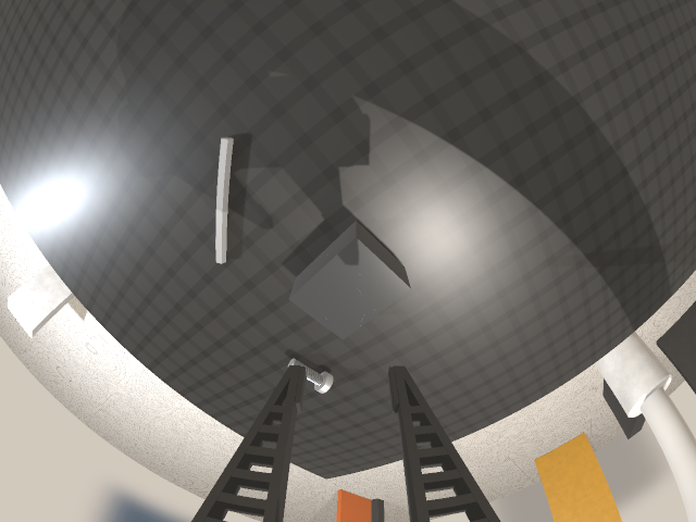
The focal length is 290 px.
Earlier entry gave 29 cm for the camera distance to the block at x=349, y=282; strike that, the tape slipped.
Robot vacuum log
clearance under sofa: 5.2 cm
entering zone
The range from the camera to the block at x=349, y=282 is 13.6 cm.
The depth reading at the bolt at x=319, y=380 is 18.7 cm.
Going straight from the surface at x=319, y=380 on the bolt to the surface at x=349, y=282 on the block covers 8.9 cm.
